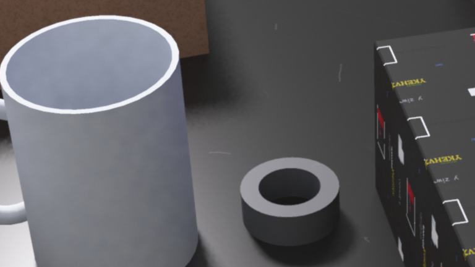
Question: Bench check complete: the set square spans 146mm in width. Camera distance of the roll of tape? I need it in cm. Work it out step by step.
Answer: Real size ~ 4.9 cm
Endpoints: (241, 201), (339, 201)
Size in the image = 339 - 241 = 98 px
Focal length ~ 1430 px
Distance = focal length * real size / size in the image = 1430 * 4.9 / 98 = 71.5 cm
